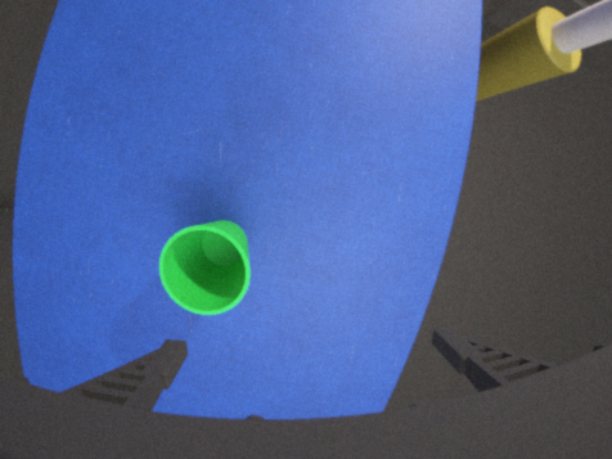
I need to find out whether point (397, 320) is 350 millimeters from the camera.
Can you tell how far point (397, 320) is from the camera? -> I'd estimate 346 millimeters.
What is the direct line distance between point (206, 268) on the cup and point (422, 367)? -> I'd say 1432 millimeters.
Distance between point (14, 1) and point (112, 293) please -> Just about 1887 millimeters.
